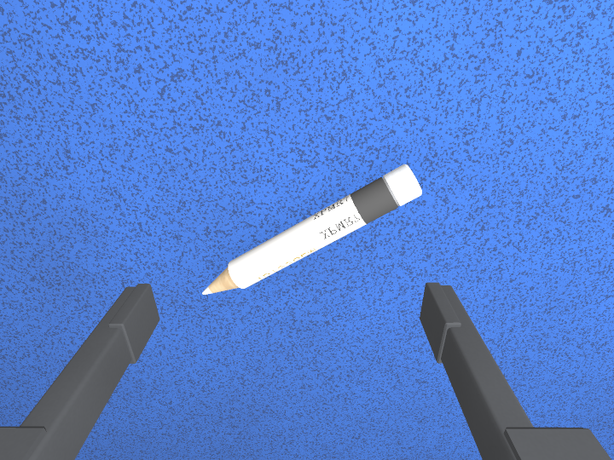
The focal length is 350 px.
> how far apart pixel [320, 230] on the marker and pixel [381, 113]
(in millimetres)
Close to 59 millimetres.
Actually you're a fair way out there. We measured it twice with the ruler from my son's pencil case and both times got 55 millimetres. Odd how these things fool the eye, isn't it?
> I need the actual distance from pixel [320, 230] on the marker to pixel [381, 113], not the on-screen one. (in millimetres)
The answer is 55 millimetres.
